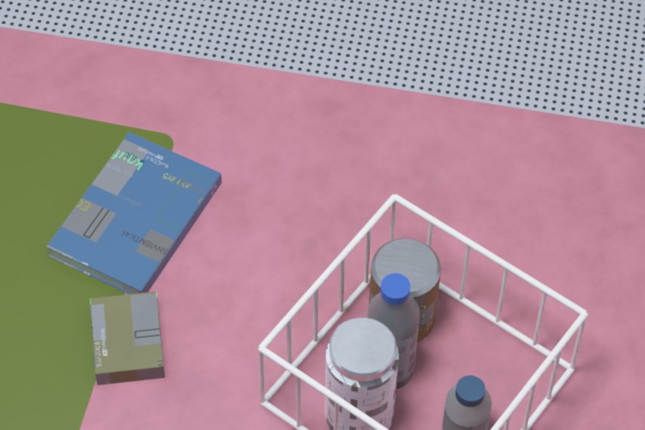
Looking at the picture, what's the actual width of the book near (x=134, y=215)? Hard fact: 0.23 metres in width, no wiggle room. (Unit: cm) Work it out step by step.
Real span ~ 23.0 cm (as stated)
So the width is 23.0 cm.
